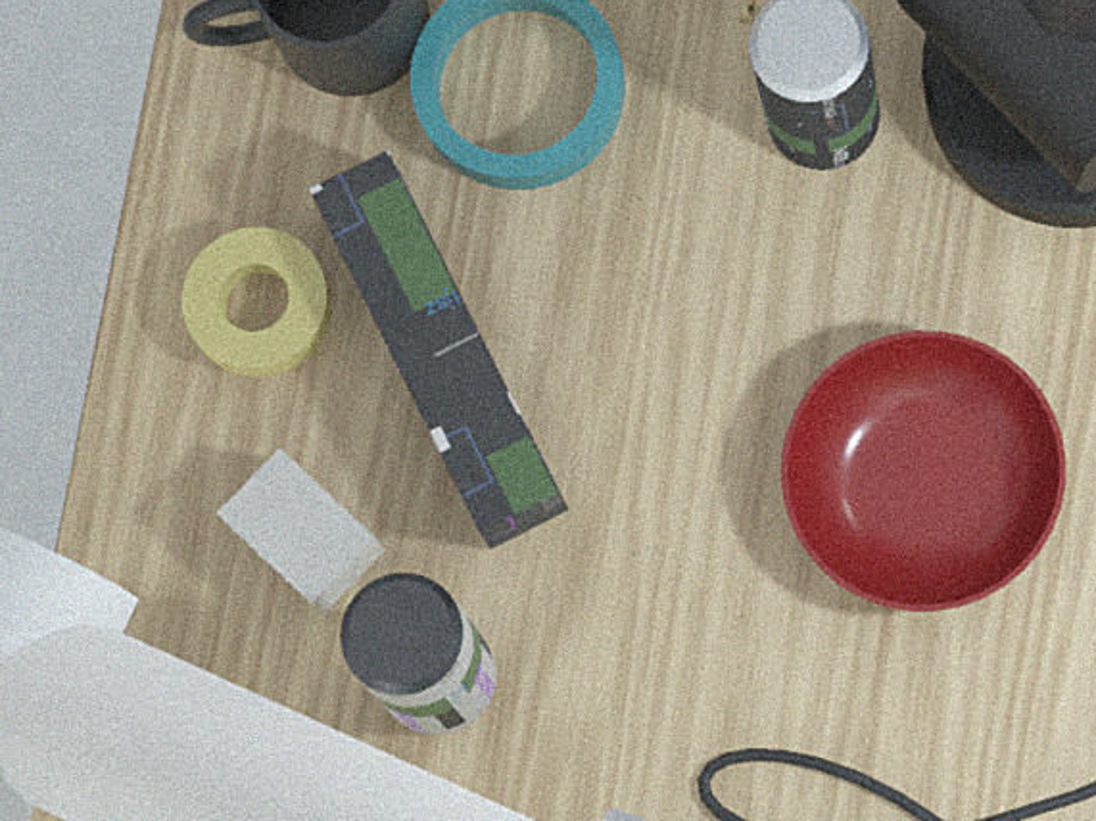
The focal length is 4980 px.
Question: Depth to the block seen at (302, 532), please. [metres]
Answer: It's about 2.24 meters away.

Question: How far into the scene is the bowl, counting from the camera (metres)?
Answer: Estimated at 2.28 meters.

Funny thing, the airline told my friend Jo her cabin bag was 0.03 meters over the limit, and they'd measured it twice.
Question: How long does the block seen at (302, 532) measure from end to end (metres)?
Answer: close to 0.07 meters

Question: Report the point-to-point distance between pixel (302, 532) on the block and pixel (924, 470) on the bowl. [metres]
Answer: Close to 0.28 meters.

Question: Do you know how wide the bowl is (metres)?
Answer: Something like 0.13 meters.

